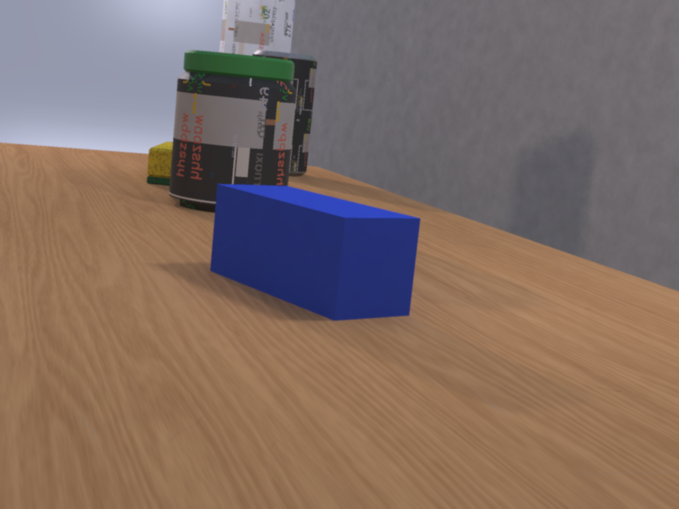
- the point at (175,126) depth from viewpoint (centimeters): 70.7
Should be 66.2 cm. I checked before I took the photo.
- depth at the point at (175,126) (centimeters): 66.2
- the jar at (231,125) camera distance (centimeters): 63.7
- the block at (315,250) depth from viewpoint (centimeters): 39
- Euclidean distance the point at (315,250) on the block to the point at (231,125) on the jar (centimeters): 26.5
